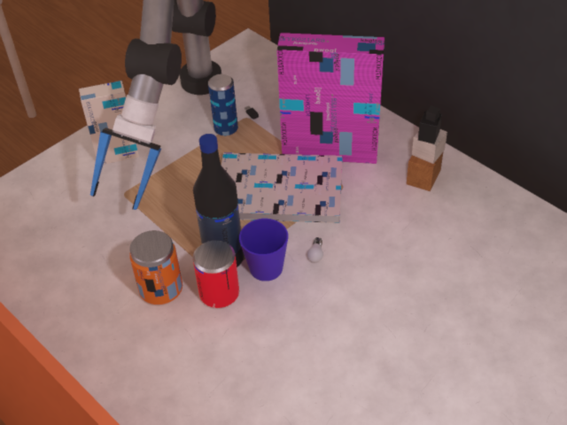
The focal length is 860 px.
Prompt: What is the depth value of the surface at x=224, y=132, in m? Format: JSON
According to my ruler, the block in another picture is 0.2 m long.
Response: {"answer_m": 1.85}

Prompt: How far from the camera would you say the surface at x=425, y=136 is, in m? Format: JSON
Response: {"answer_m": 1.65}

